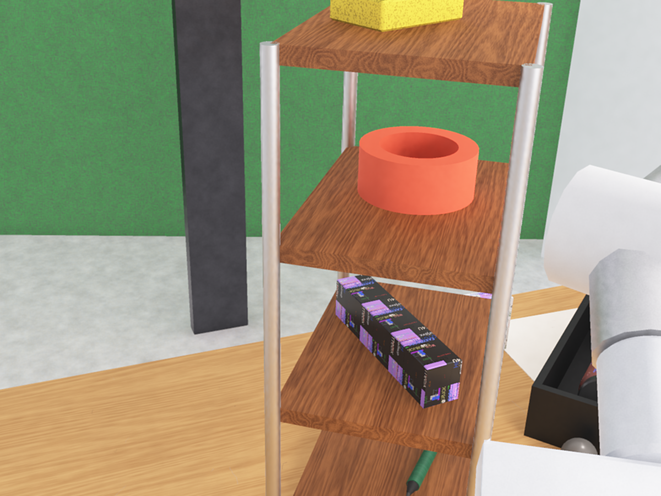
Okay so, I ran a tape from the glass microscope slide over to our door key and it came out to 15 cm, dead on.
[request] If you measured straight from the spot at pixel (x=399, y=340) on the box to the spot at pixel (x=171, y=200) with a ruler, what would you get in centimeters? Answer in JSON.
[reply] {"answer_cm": 281}
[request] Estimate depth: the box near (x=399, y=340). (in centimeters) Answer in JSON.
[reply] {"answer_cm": 78.6}
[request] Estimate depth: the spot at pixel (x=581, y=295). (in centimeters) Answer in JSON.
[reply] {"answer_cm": 134.6}
